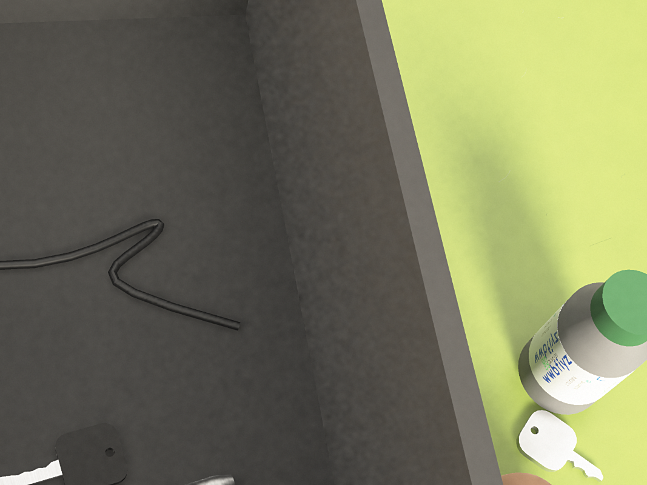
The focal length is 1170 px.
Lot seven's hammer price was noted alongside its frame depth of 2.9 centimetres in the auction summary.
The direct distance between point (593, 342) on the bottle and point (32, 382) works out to 24.5 centimetres.
